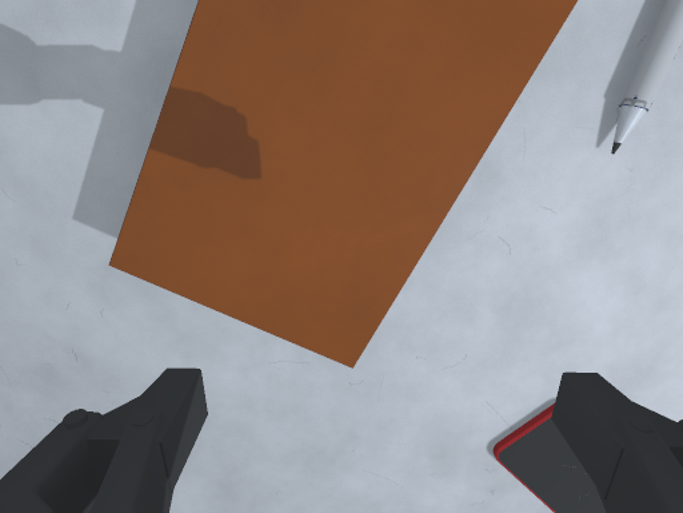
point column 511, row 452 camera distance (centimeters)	31.1
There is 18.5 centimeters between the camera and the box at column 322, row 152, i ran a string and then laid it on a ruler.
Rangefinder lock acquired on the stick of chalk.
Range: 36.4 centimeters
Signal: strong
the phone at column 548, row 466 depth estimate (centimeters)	29.7
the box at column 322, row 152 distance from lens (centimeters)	18.5
